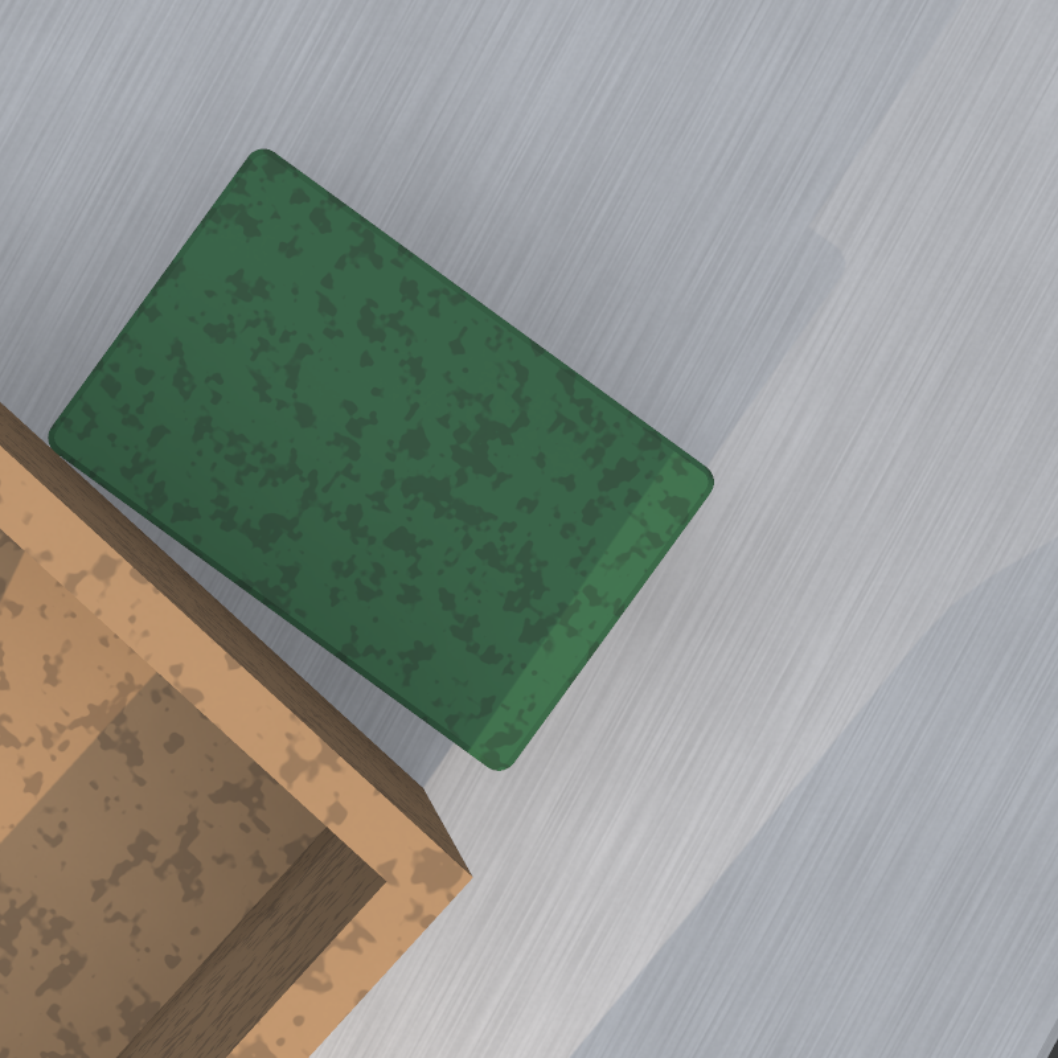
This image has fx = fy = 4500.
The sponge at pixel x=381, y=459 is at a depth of 67.1 centimetres.
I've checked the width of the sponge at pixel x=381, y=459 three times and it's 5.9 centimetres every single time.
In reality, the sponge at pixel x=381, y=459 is 5.9 centimetres wide.
